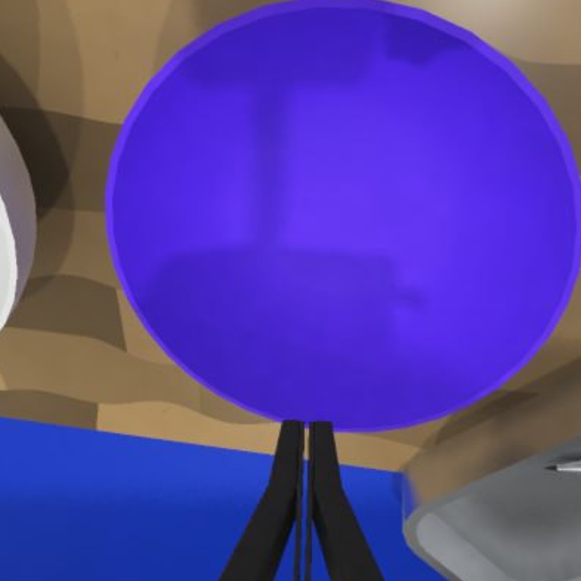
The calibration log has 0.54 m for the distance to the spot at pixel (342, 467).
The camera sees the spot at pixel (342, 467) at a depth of 0.54 m.
